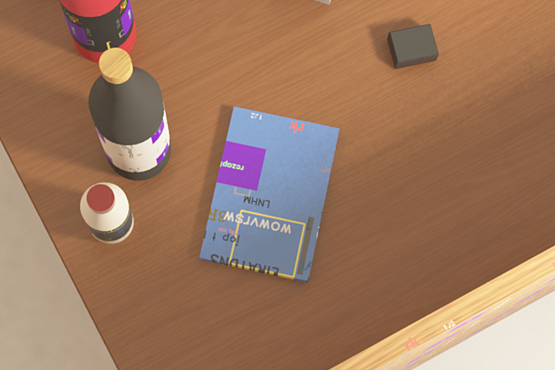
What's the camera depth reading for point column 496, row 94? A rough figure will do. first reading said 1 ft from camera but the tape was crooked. 5 ft
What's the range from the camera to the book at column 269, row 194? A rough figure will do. 5 ft
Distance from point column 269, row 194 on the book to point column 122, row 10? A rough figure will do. 1 ft
